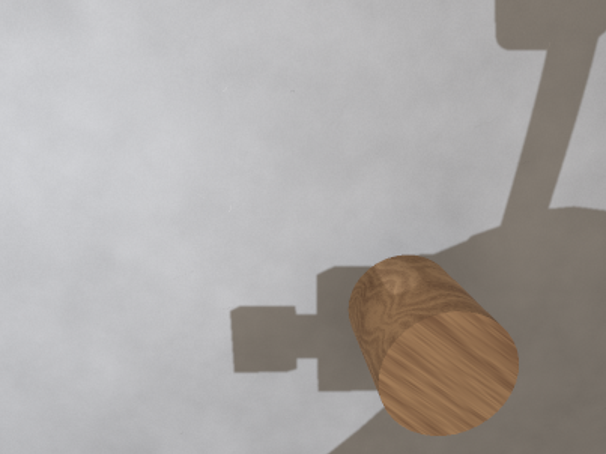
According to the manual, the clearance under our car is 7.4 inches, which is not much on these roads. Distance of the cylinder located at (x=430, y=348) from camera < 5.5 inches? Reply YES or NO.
NO
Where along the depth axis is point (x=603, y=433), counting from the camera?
~11.9 inches
